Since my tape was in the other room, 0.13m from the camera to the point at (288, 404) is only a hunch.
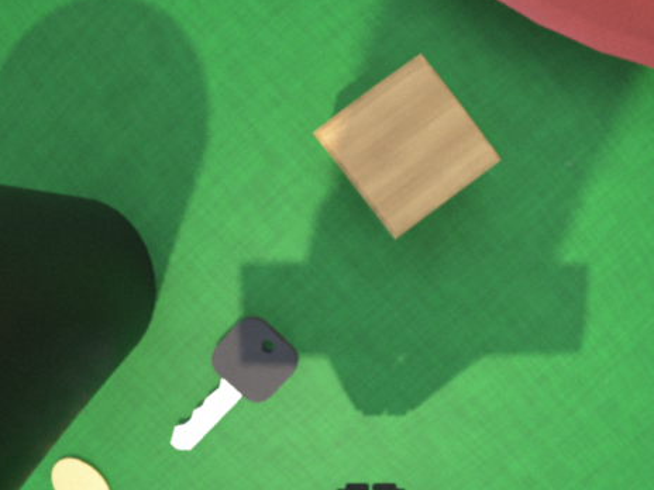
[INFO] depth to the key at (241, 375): 0.15m
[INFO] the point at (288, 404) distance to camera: 0.15m
